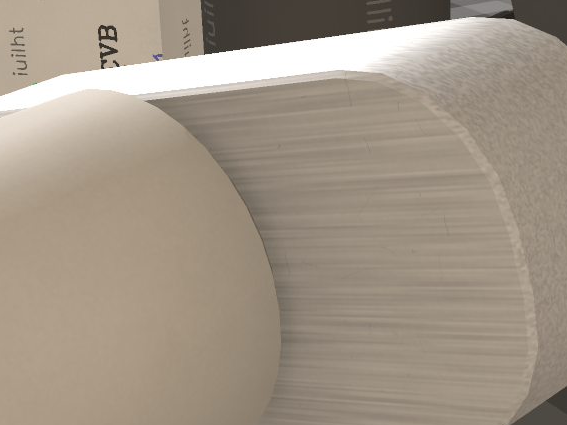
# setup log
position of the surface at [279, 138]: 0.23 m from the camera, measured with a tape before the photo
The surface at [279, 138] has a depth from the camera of 0.23 m.
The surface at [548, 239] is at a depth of 0.21 m.
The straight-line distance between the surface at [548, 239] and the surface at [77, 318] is 0.06 m.
